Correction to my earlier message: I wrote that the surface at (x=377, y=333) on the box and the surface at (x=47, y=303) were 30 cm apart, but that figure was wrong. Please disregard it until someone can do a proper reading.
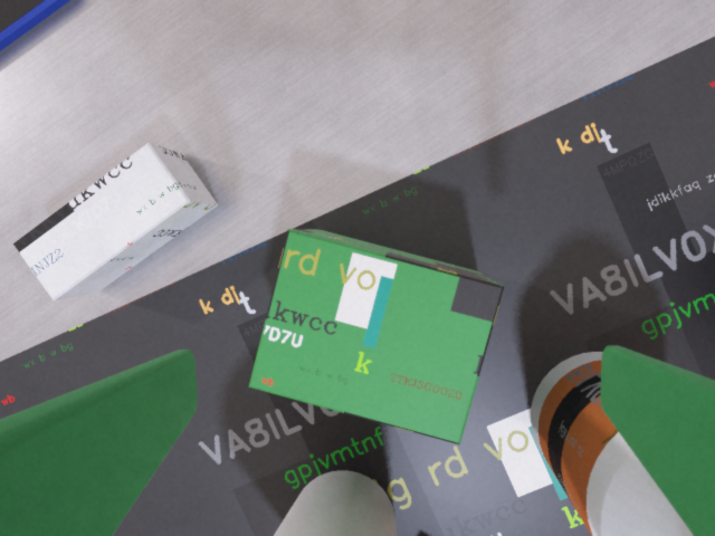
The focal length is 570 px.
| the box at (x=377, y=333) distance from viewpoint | 18 cm |
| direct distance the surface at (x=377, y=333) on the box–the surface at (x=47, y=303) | 16.8 cm |
